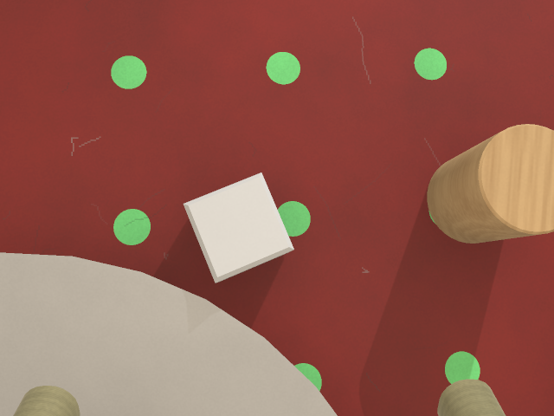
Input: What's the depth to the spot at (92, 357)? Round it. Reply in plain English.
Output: Approximately 16 centimeters.
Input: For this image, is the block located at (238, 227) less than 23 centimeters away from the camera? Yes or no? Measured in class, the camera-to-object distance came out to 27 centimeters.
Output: No
